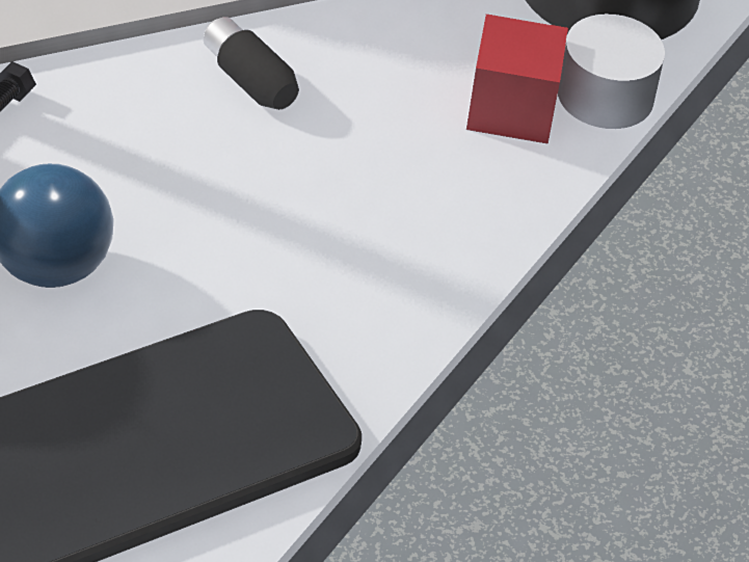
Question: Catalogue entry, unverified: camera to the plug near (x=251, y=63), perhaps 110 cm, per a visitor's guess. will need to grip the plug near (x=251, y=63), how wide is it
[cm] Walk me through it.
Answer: Distance from the camera ~ 97.4 cm
Edge pixels: (234, 80), (267, 45)
Size in the image = sqrt((267 - 234)**2 + (80 - 45)**2) = 48 px
Focal length ~ 2590 px
True size = distance from the camera * size in the image / focal length = 97.4 * 48 / 2590 = 1.8 cm
